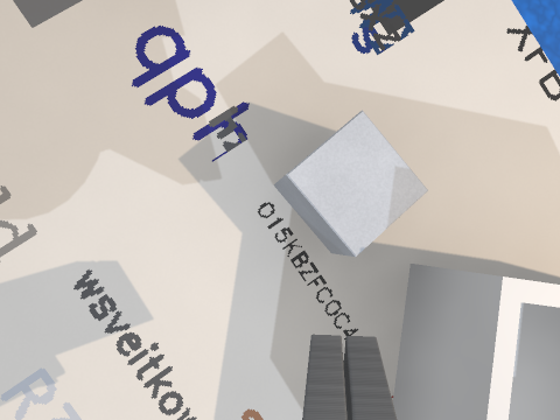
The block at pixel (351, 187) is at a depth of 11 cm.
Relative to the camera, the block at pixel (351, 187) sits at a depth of 11 cm.
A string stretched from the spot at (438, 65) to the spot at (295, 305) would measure 7.6 cm.
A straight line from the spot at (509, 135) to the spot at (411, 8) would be 4.5 cm long.
